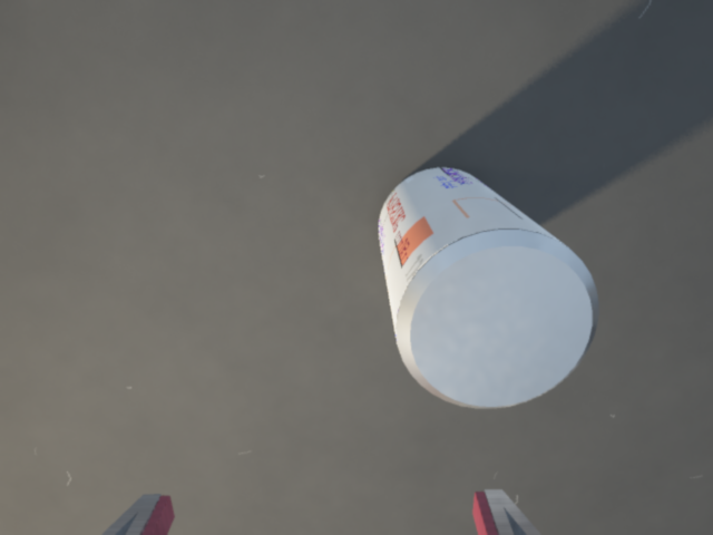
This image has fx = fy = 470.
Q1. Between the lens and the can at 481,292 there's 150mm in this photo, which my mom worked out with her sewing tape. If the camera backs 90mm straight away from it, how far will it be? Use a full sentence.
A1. It works out to 240mm.

